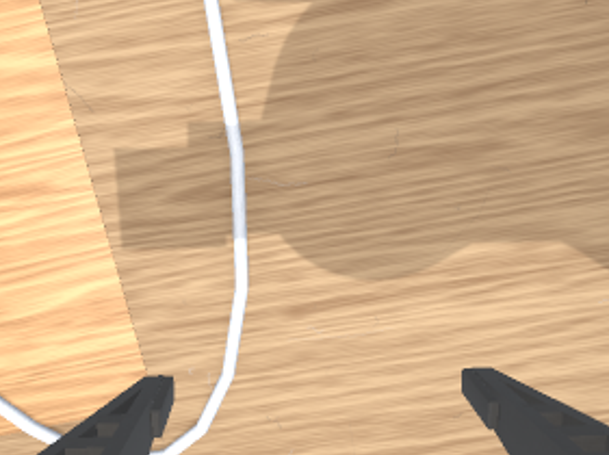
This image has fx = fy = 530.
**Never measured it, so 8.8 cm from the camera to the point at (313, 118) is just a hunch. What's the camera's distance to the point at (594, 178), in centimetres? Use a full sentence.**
The distance from the camera to the point at (594, 178) is 23 cm.

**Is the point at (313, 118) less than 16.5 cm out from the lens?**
No.

